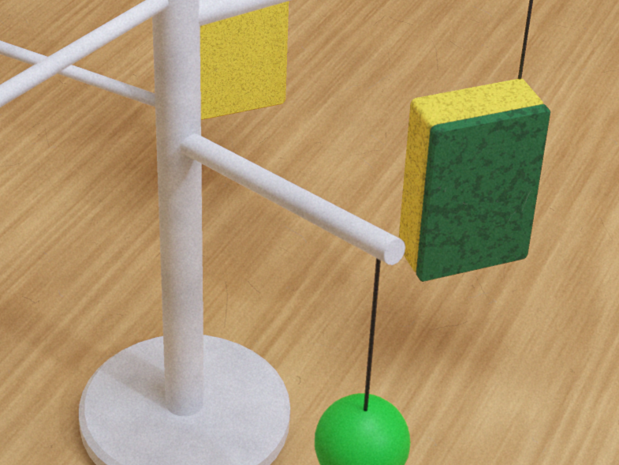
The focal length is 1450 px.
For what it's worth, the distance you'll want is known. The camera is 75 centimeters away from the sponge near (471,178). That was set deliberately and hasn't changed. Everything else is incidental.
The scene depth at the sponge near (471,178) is 75 centimeters.
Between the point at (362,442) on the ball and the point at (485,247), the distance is 17.3 centimeters.
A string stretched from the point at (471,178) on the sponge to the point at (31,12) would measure 54.4 centimeters.
